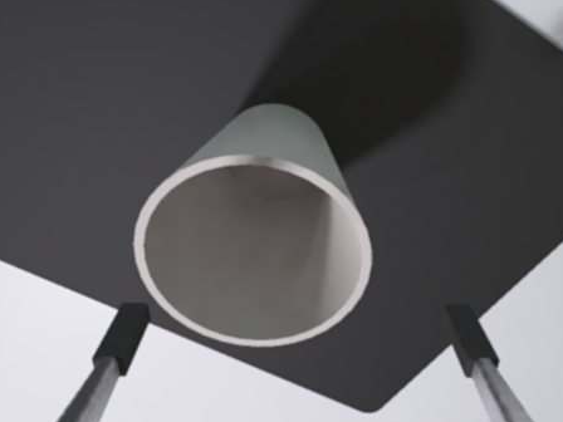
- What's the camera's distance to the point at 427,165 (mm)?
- around 209 mm
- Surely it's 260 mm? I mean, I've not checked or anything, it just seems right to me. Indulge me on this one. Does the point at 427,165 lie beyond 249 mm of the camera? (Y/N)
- N
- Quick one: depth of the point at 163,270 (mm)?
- around 153 mm
